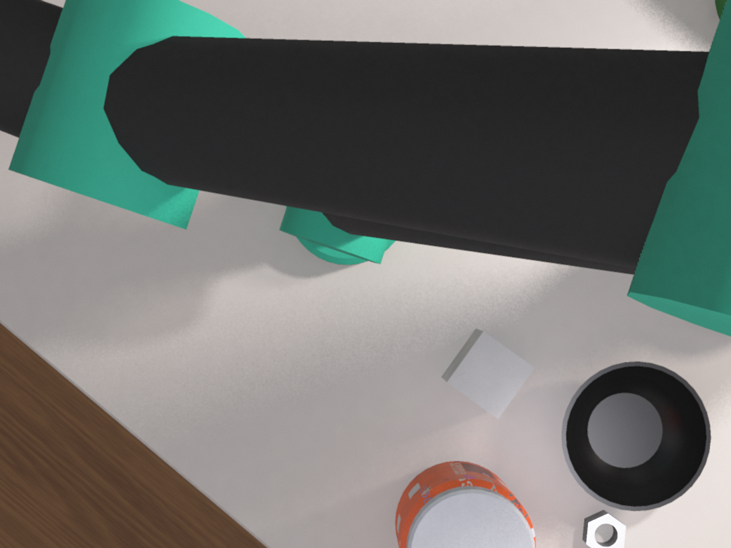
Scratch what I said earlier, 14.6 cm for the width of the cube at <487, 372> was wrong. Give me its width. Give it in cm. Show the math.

Distance from the camera: about 74.3 cm
Edges: (458, 352), (516, 393)
Apparent span = sqrt((516 - 458)^2 + (393 - 352)^2) = 71 px
Focal length: about 1120 px
Real span = distance from the camera * apparent span / focal length = 74.3 * 71 / 1120 = 4.7 cm
